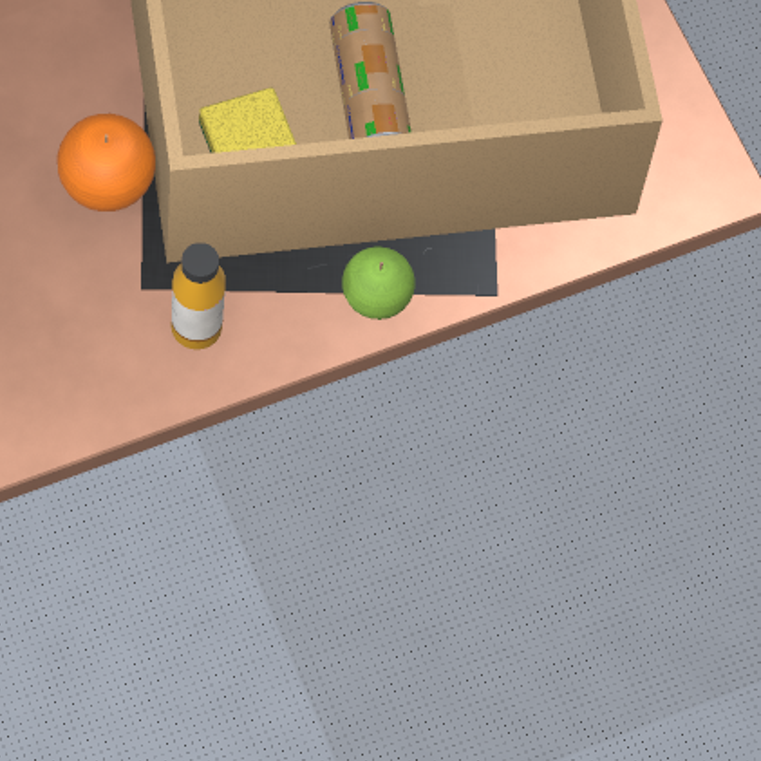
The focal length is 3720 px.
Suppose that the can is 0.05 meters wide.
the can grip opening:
0.05 meters
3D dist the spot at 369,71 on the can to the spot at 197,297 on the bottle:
0.27 meters
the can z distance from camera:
3.03 meters
